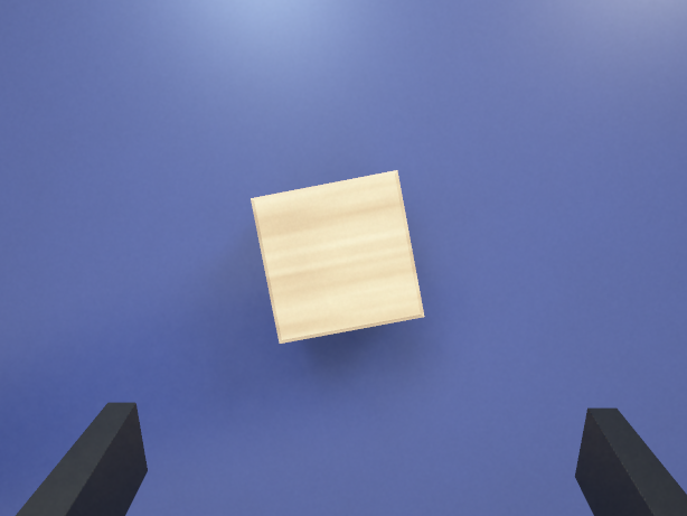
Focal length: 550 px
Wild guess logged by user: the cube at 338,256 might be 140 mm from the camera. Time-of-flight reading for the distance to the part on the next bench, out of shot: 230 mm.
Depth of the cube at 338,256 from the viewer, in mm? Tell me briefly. Its depth is about 176 mm.
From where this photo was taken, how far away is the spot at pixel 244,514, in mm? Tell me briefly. It's roughly 229 mm from the lens.
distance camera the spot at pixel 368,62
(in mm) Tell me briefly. The camera is 219 mm from the spot at pixel 368,62.
